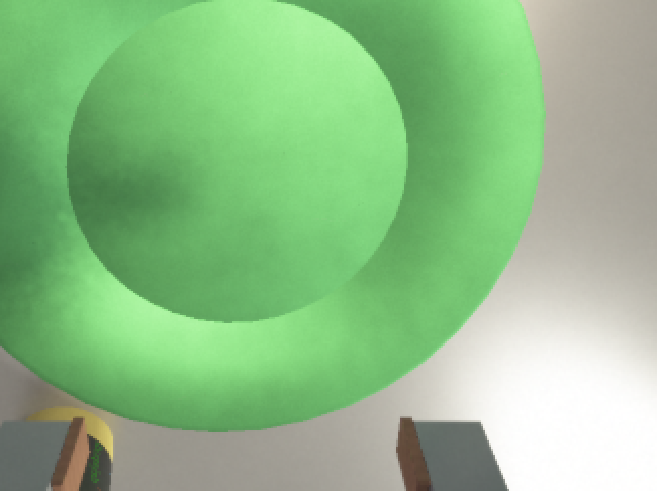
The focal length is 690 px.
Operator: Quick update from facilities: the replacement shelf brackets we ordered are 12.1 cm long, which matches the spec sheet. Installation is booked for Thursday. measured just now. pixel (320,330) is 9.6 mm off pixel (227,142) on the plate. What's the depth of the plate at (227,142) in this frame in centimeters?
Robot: About 26.6 cm from the camera.
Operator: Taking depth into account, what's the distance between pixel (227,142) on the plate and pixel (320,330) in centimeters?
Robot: About 9.6 cm, going by the photo. Is 9.6 mm a typo?
